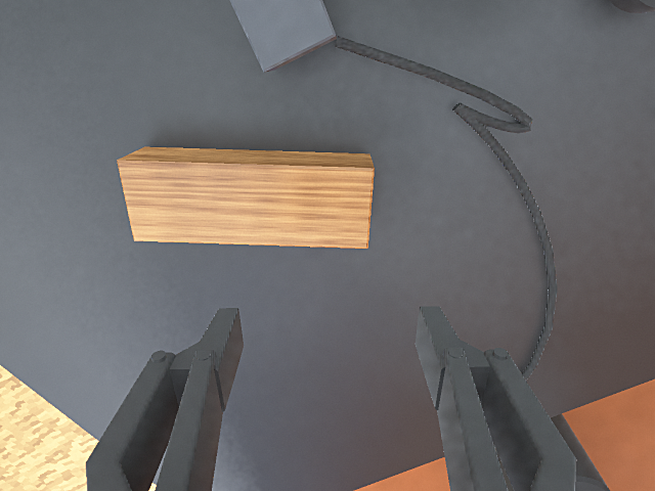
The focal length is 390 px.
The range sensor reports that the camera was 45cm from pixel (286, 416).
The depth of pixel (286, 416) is 45cm.
